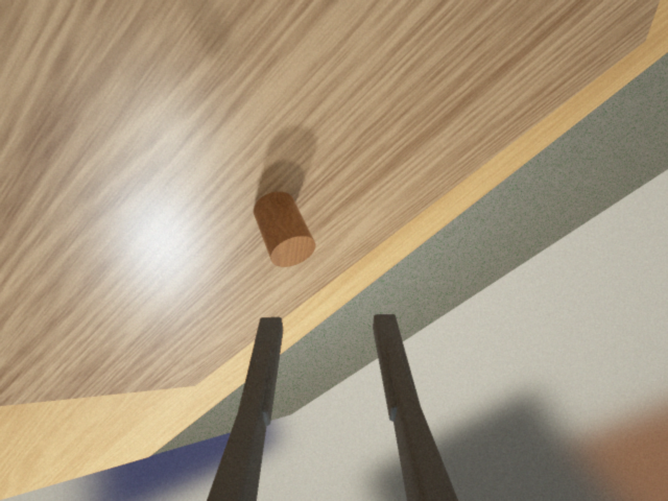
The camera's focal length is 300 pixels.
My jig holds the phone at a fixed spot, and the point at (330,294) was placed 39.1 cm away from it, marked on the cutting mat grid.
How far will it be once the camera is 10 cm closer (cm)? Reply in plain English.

It works out to 29.1 cm.

